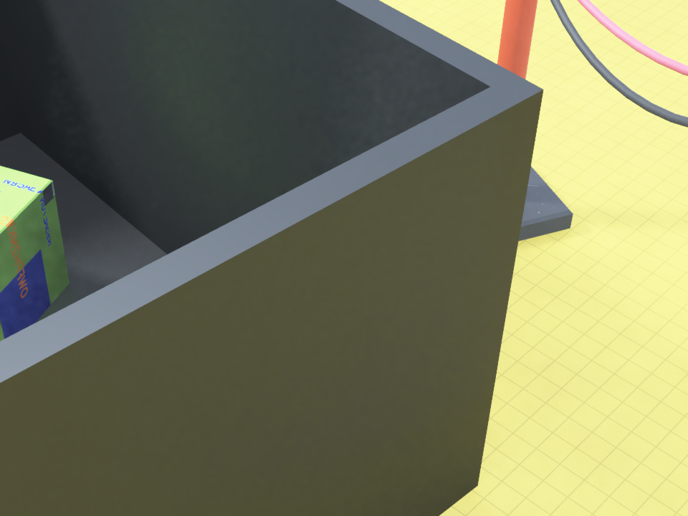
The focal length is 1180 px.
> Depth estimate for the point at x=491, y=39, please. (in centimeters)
87.2
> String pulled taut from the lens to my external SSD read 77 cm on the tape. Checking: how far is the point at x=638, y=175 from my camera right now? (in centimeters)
74.7
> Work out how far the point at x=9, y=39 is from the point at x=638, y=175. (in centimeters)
39.8
